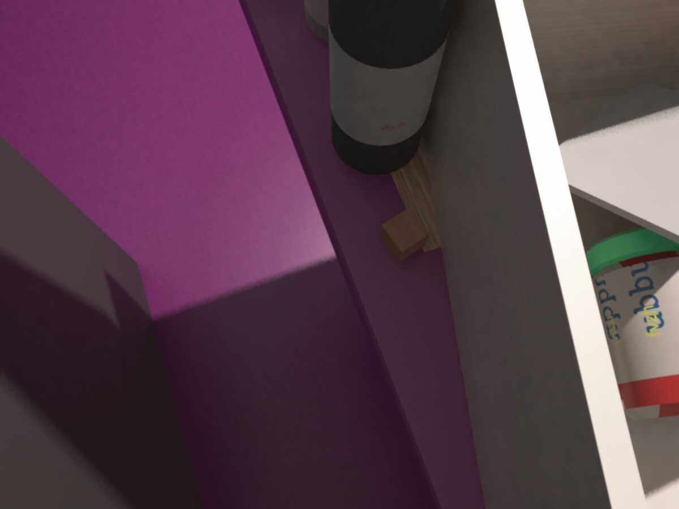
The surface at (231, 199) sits 120.2 centimeters from the camera.
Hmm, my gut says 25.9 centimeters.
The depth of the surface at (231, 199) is 120.2 centimeters.
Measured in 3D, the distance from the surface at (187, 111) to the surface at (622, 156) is 108.8 centimeters.
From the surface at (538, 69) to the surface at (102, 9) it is 136.9 centimeters.
